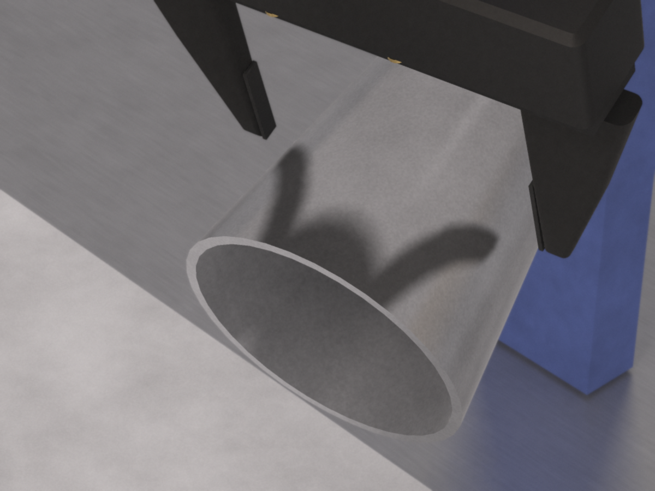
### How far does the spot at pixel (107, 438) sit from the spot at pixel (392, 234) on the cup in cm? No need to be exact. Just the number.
44

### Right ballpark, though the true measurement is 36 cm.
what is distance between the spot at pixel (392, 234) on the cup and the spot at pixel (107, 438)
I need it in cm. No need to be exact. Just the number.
36

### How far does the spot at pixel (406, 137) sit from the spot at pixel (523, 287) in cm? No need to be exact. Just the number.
136

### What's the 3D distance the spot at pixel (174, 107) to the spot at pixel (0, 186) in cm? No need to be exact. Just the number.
20

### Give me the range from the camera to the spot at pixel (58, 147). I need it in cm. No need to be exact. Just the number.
212

